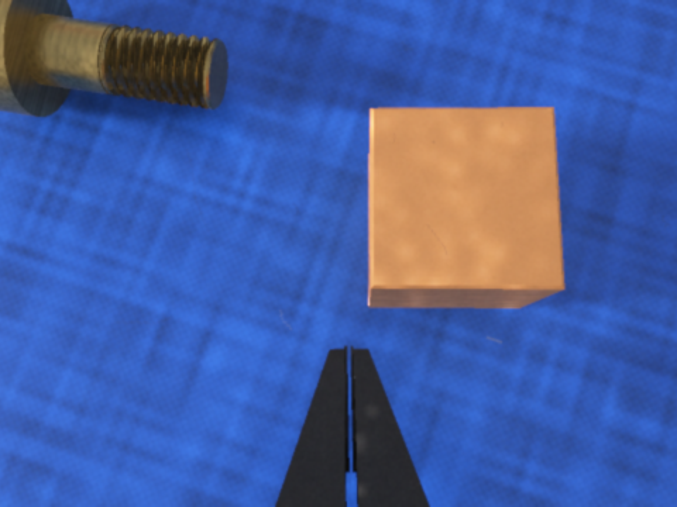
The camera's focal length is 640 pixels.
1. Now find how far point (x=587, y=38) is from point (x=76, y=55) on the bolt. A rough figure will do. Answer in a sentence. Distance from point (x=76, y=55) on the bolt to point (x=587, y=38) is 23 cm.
It comes to 23 cm.
